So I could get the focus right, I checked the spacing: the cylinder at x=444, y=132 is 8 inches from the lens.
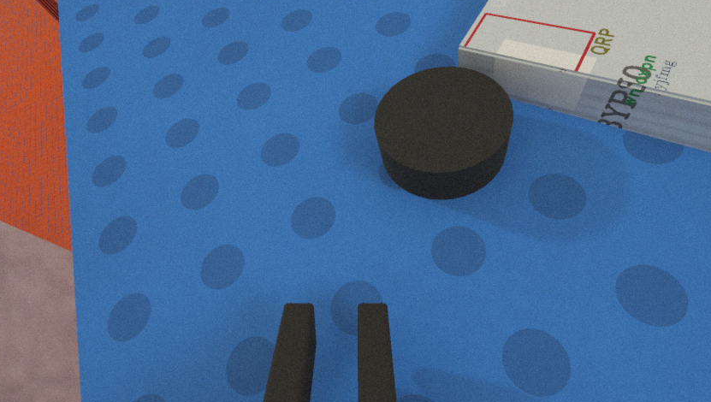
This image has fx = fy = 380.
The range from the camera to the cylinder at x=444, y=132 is 8 inches.
